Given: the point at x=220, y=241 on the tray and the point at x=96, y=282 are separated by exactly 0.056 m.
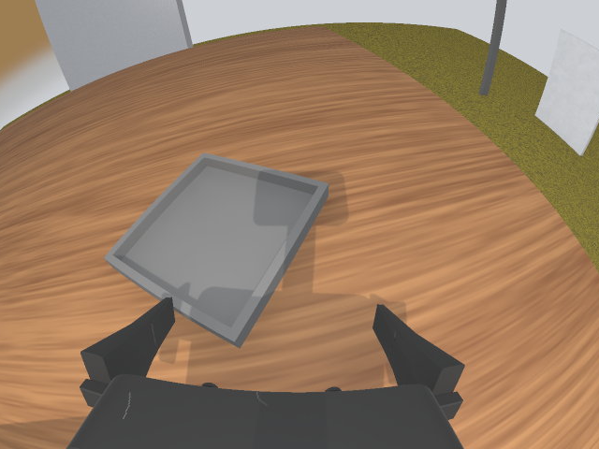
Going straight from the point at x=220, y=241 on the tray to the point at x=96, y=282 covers 0.056 m.
